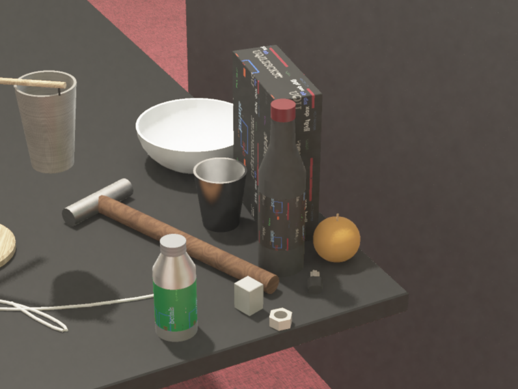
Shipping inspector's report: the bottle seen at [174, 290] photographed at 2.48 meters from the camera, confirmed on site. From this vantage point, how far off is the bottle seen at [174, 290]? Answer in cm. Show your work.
Distance from the camera ≈ 248.0 cm (your figure)
So the depth is 248.0 cm.
